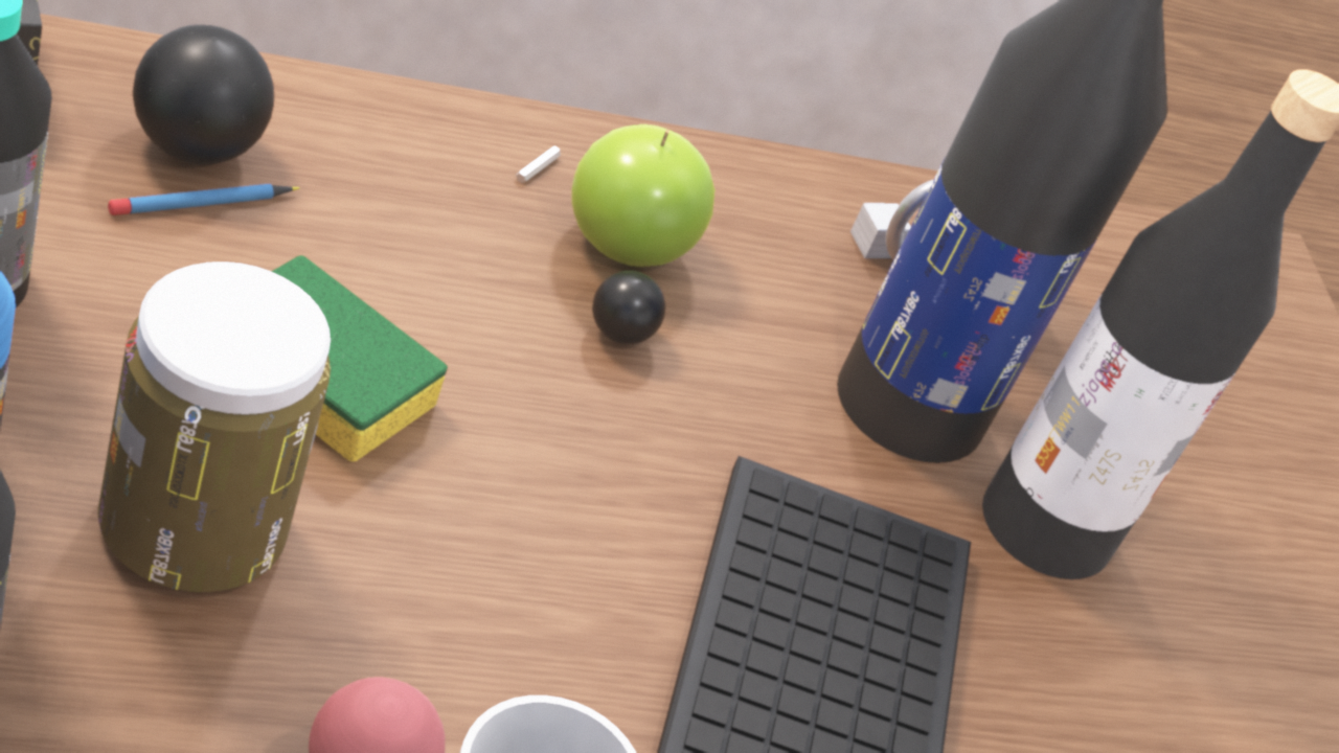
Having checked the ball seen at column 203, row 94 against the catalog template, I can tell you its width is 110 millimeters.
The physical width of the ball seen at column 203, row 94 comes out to 110 millimeters.
